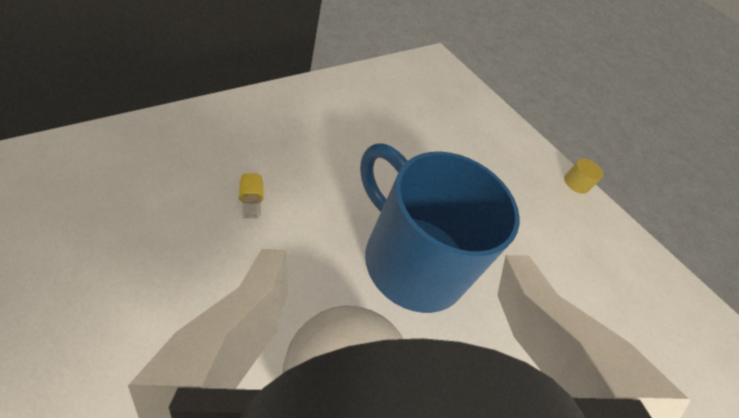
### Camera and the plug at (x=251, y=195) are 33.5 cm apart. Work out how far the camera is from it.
33.5 cm

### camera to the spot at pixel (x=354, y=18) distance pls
Approx. 234.1 cm

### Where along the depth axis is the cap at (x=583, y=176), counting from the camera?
Approx. 43.8 cm

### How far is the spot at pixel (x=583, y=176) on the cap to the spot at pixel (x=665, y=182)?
Approx. 208.9 cm

